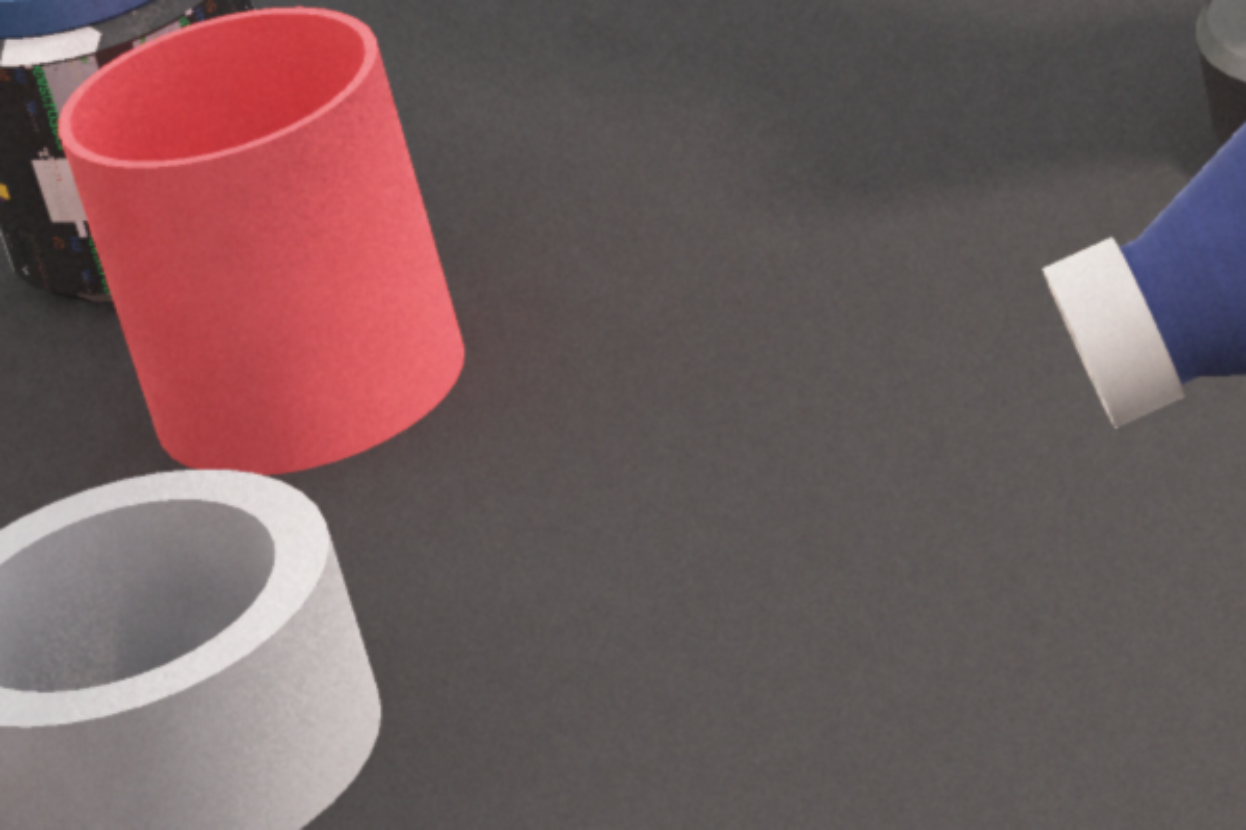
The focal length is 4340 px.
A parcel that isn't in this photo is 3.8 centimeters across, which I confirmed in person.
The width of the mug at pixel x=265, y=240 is 8.3 centimeters.
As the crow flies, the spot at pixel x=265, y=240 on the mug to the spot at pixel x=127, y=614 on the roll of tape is 10.6 centimeters.
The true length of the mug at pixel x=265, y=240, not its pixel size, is 12.5 centimeters.
